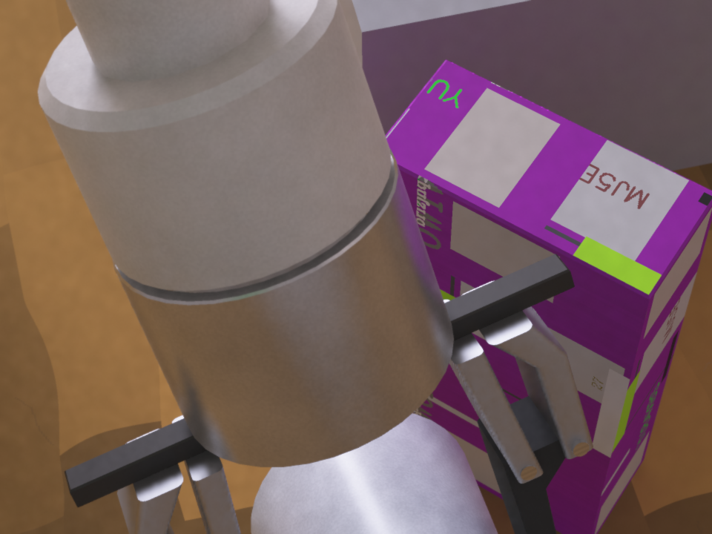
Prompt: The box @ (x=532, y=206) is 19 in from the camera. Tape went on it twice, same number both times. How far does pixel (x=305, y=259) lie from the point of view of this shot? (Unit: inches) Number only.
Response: 14.9

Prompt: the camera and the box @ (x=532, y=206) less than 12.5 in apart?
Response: No

